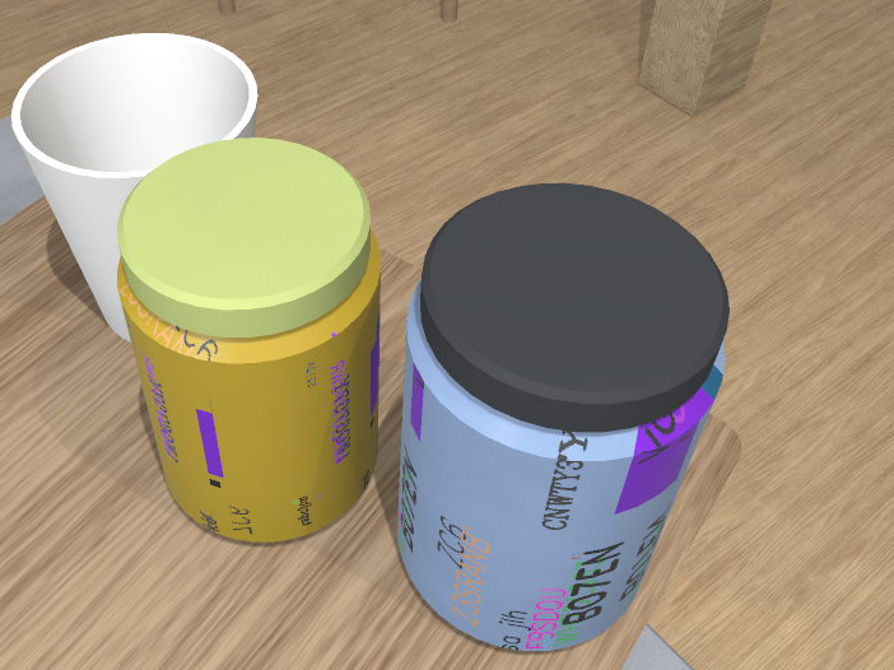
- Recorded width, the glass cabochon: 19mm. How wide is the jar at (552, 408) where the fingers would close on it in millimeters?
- ~77 mm
